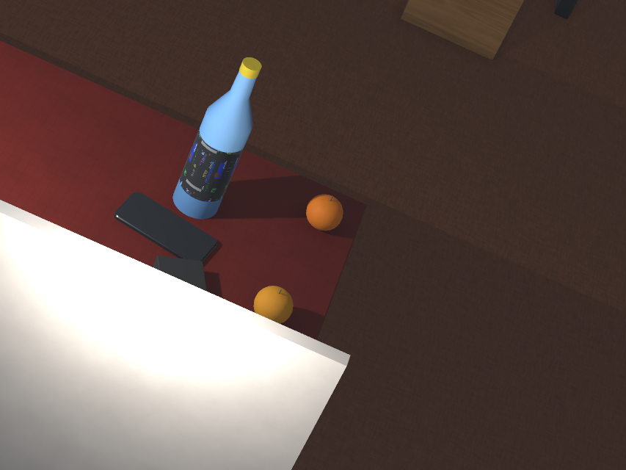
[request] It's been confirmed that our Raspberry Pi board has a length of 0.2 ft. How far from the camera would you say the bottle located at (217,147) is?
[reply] about 9.1 ft
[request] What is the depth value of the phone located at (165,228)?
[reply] about 9.3 ft
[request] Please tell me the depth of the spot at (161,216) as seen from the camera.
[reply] about 9.3 ft
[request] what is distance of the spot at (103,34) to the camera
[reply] about 14.1 ft
